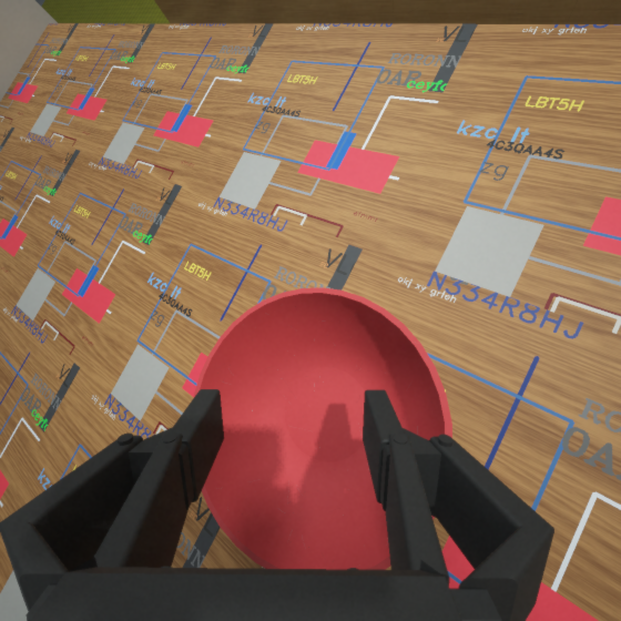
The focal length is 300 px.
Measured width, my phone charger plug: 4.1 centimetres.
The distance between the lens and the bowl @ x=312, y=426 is 19.1 centimetres.
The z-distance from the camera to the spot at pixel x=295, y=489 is 17.7 centimetres.
